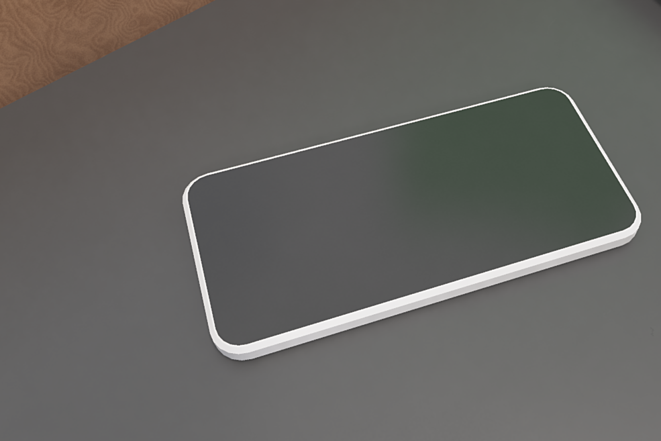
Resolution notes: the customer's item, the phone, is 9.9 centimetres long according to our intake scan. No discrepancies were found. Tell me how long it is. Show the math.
True span ≈ 9.9 cm (from the question)
So the length is 9.9 cm.
